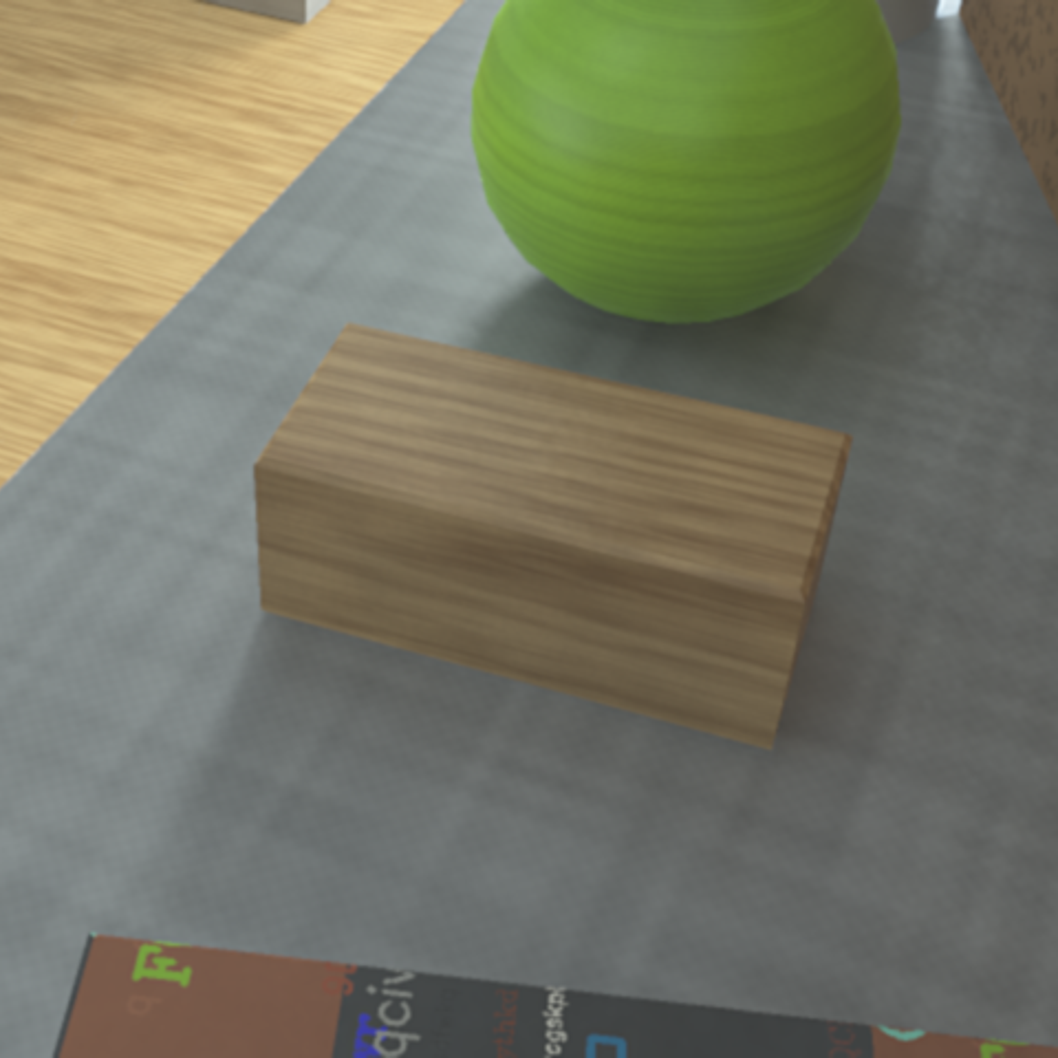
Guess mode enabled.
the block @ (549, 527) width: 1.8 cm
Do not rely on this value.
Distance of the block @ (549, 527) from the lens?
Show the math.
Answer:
Real span ≈ 3.8 cm
Edge pixels: (495, 672), (577, 374)
Span in pixels = √((577 - 495)² + (672 - 374)²) = 309 px
Focal length ≈ 1810 px
Distance from the camera = focal length × real span / span in pixels = 1810 × 3.8 / 309 = 22.3 cm
